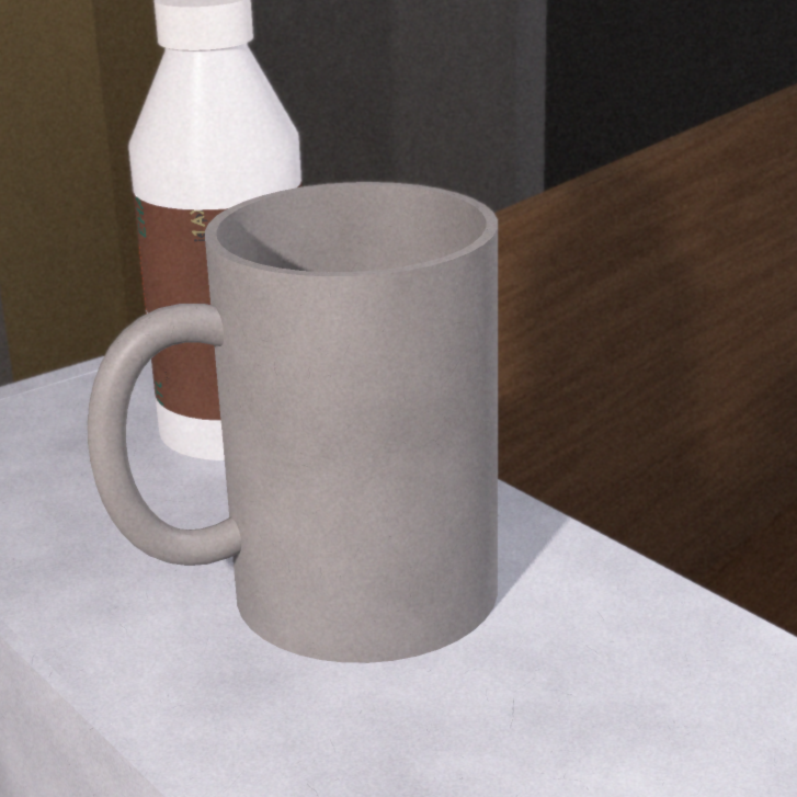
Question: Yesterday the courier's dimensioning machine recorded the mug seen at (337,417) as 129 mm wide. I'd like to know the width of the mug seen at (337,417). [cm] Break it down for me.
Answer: True size ≈ 12.9 cm (from the question)
No estimate is needed, so the answer is 12.9 cm.
